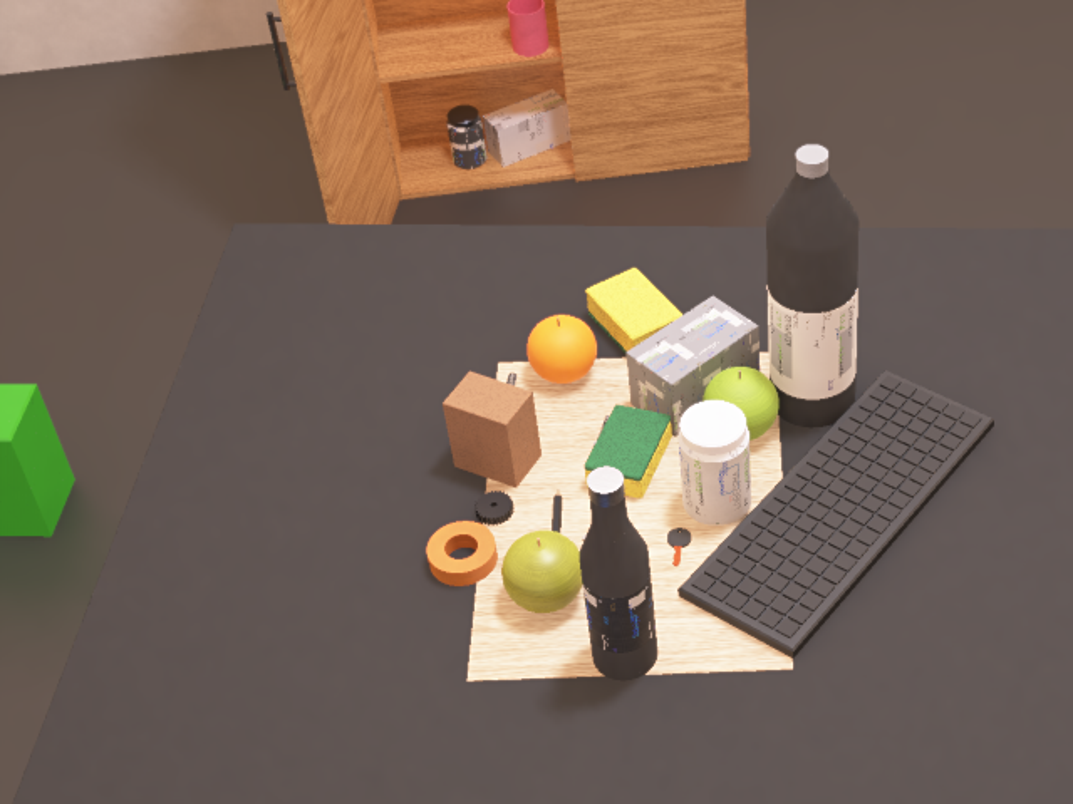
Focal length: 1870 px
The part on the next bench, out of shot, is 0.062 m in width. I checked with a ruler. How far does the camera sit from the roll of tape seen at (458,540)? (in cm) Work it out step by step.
True span: about 6.5 cm
Endpoints: (428, 553), (497, 553)
Span in pixels = 497 - 428 = 69 px
Distance = focal length * true span / span in pixels = 1870 * 6.5 / 69 = 176.2 cm
